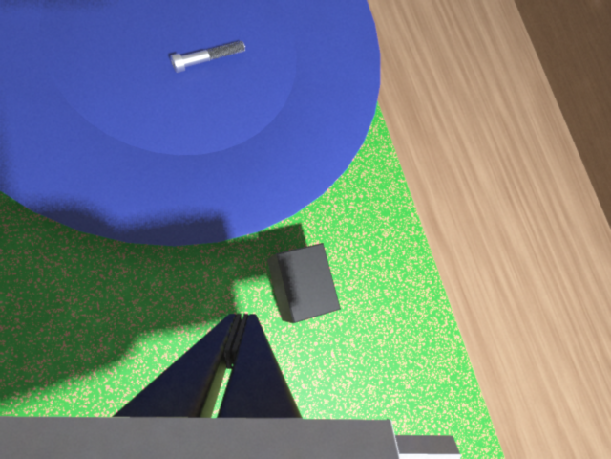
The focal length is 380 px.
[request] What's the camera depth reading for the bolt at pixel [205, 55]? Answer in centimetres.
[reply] 21.2 cm
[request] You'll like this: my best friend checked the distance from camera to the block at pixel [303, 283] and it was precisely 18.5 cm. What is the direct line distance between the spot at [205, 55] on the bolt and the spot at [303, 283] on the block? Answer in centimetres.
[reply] 13.8 cm
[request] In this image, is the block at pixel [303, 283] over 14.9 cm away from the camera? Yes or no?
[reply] Yes
